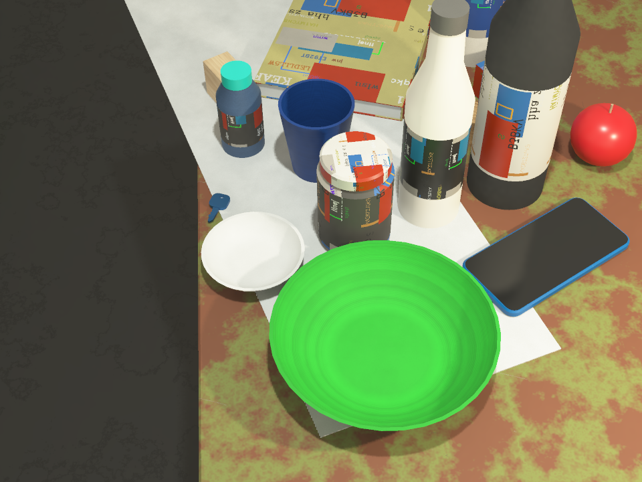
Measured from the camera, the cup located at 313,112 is 92.5 centimeters away.
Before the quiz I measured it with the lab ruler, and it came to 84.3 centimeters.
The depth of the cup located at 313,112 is 84.3 centimeters.
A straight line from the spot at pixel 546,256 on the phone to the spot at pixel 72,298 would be 101.1 centimeters long.
